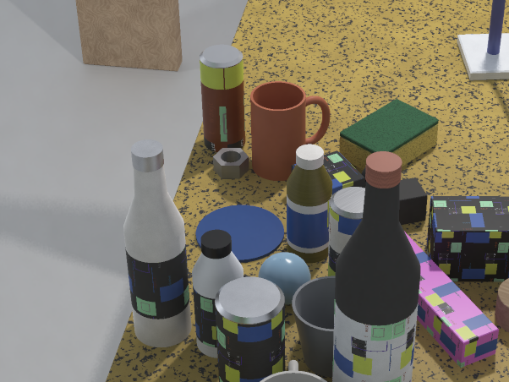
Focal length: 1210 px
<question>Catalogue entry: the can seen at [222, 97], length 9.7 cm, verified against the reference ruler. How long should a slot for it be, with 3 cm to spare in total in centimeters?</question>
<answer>12.7 cm.</answer>
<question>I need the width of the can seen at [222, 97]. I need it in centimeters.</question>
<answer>3.8 cm.</answer>
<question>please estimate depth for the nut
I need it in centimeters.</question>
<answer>111 cm.</answer>
